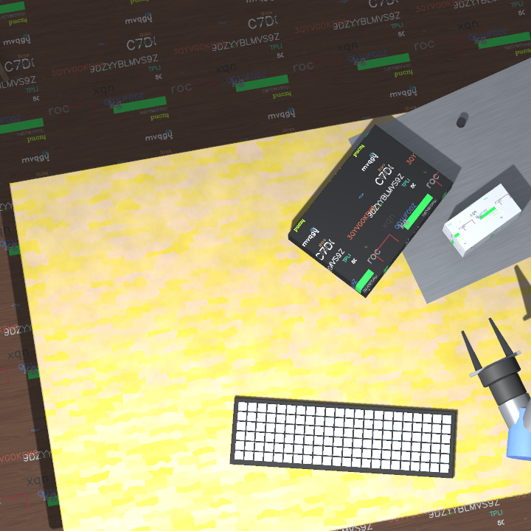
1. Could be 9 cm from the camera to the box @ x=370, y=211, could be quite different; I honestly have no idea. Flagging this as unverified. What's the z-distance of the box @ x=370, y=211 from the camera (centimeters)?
331 centimeters
